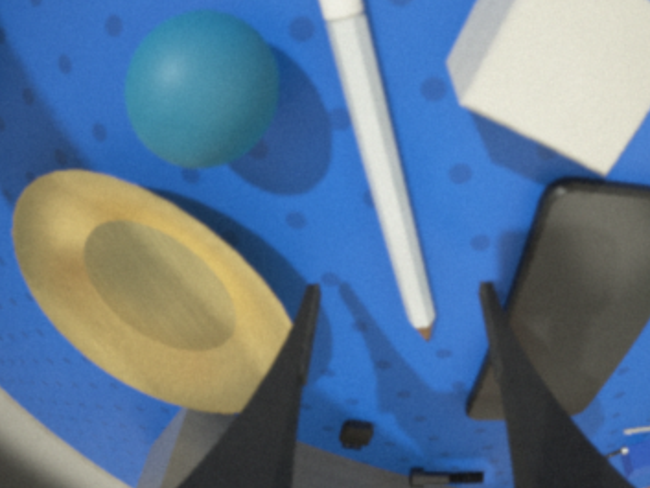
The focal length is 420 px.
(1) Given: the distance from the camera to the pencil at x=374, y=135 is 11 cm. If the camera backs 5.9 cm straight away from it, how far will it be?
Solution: Going by the figure you gave, it's 16.9 cm.
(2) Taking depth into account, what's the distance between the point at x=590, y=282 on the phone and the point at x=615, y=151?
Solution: I get 7.7 cm.
